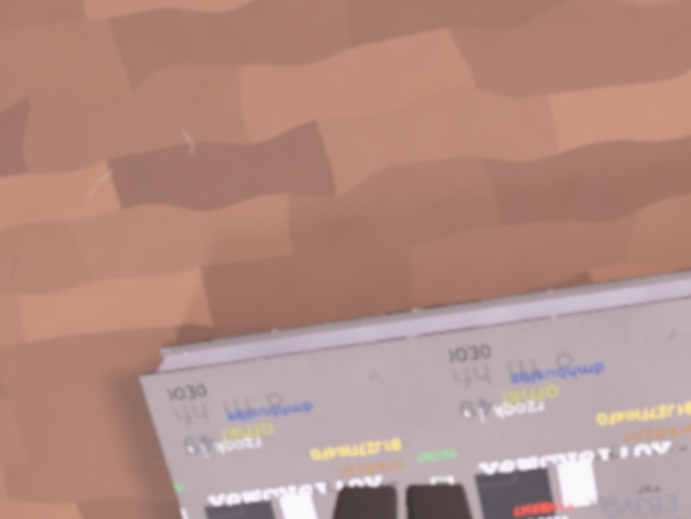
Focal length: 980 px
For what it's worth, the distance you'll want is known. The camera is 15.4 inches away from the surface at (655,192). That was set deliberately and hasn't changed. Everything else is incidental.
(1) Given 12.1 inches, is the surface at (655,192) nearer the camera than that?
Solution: no
